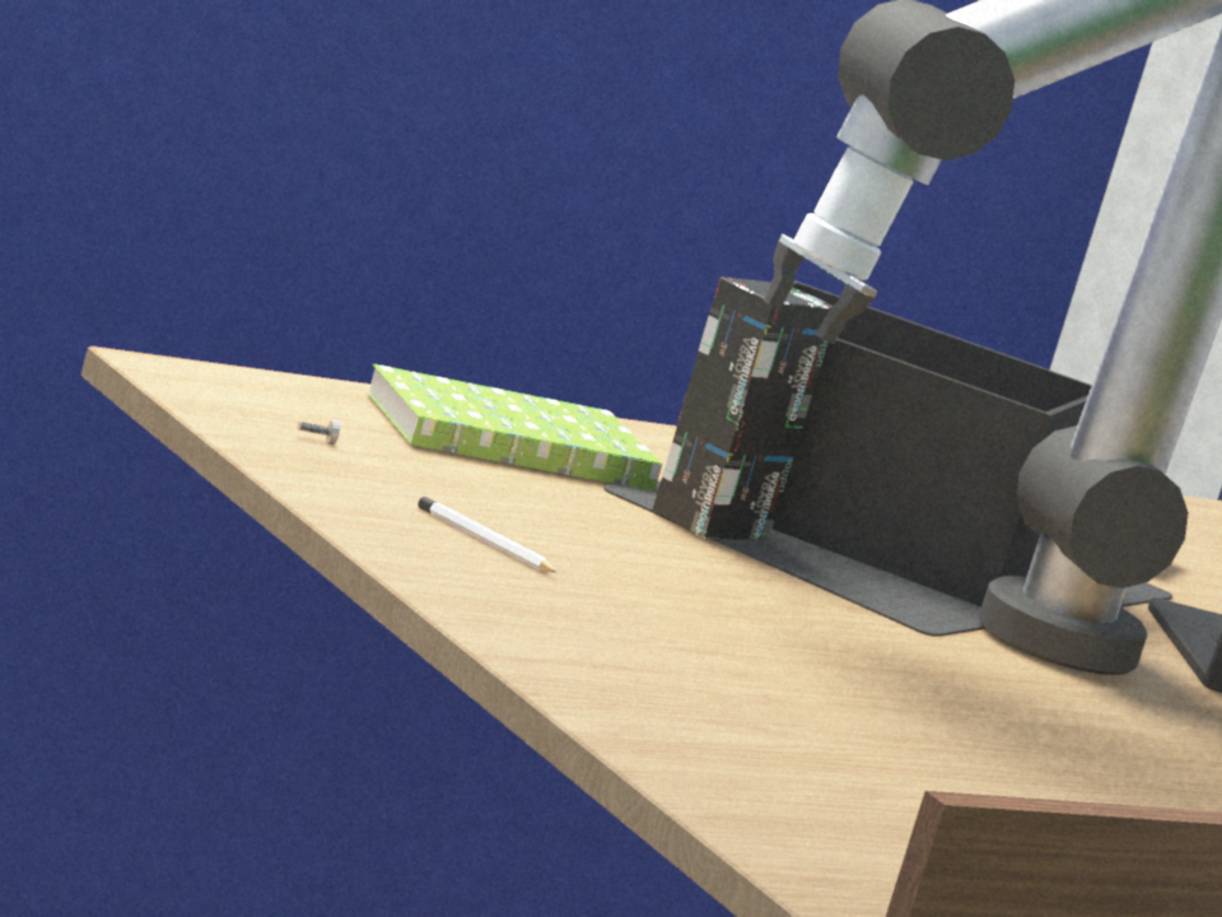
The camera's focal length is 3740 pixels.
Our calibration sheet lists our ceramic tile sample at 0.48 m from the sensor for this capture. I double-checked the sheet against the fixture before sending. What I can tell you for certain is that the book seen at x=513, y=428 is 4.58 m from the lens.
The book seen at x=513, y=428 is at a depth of 4.58 m.
